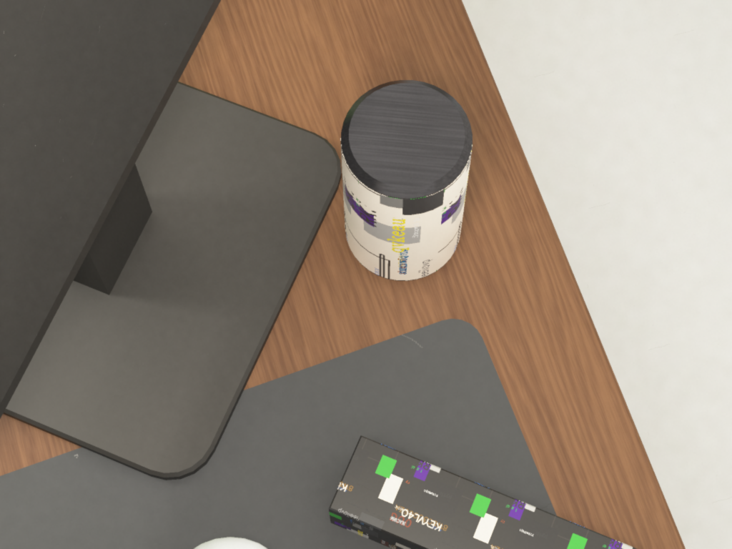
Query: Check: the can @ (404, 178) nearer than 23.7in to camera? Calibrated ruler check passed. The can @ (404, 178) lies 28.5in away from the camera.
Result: no
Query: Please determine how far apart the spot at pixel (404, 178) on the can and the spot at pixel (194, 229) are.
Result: approximately 6.4in
